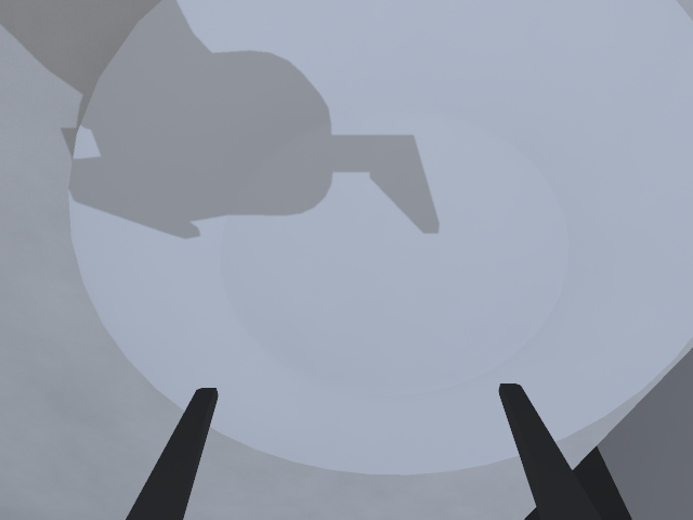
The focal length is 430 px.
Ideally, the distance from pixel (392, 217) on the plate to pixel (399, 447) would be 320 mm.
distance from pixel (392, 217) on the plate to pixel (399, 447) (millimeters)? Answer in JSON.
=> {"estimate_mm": 147}
